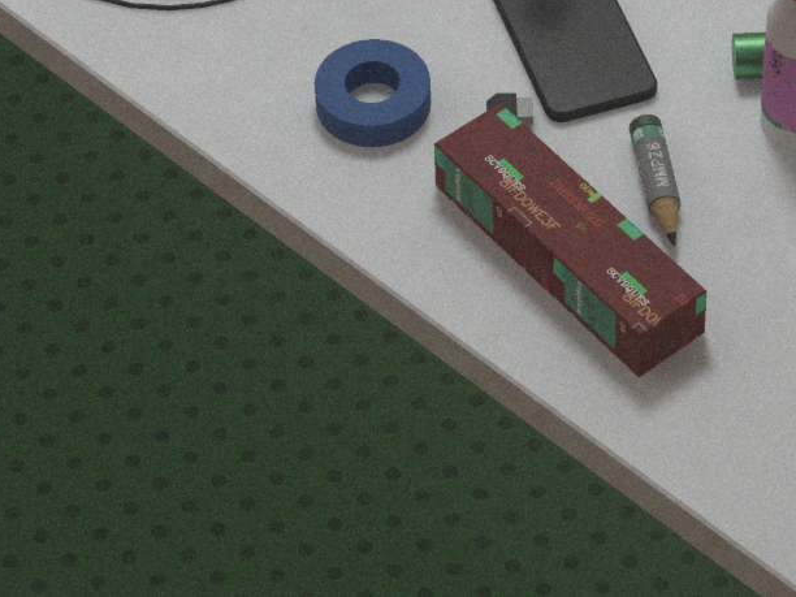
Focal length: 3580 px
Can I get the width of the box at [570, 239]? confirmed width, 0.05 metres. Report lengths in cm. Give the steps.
Real size = 5.0 cm (from the question)
So the width is 5.0 cm.
